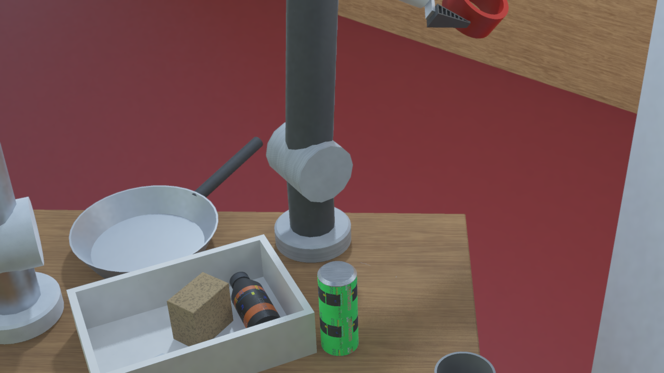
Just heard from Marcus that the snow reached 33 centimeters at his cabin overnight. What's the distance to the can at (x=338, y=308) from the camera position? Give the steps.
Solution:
Real span ≈ 5.1 cm
Opposite edges: (319, 309), (357, 308)
Apparent span = √((357 - 319)² + (309 - 308)²) = 38 px
Focal length ≈ 880 px
Depth = focal length · real span / apparent span = 880 · 5.1 / 38 = 118.1 cm
